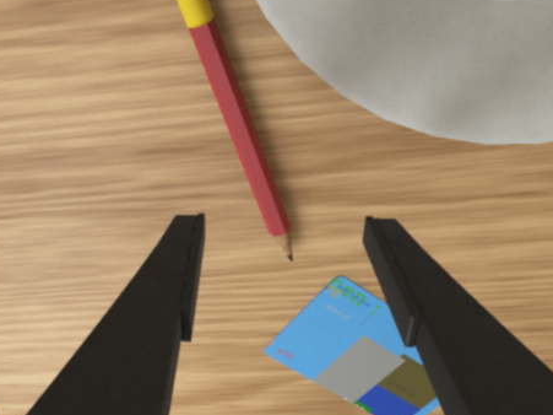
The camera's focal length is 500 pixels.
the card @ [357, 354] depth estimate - 0.23 m
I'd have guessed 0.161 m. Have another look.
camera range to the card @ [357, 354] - 0.23 m
